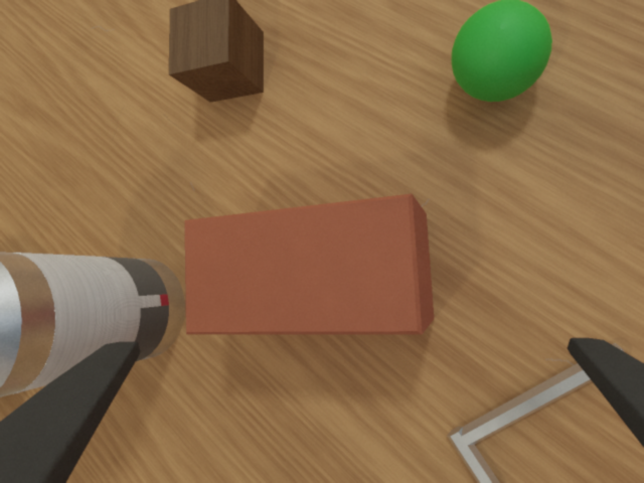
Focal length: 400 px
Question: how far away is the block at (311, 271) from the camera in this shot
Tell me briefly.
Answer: 0.17 metres, roughly.

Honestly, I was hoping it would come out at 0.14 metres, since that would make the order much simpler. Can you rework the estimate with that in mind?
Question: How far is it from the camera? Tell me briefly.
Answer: That's 0.17 metres.

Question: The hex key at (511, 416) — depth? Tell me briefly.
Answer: The depth is 0.187 metres.

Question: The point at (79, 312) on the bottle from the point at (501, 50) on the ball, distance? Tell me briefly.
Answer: It's about 0.223 metres.

